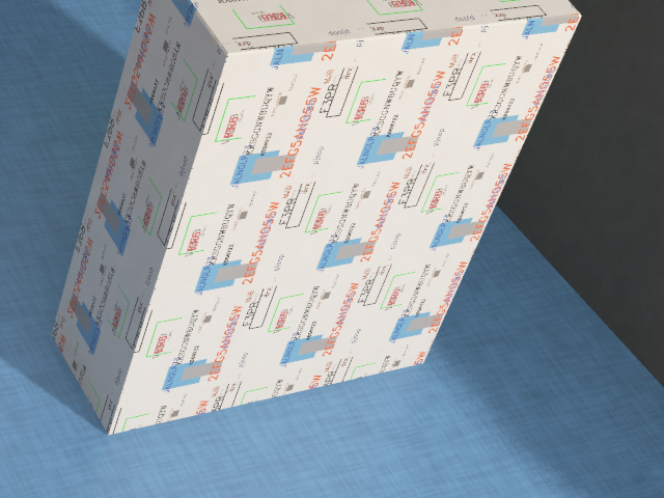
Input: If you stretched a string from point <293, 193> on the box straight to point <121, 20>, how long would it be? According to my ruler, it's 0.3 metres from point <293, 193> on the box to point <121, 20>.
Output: 0.3 metres
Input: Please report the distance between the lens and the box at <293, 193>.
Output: 0.74 metres
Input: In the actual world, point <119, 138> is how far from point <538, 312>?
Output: 0.271 metres
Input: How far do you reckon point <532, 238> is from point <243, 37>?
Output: 0.327 metres
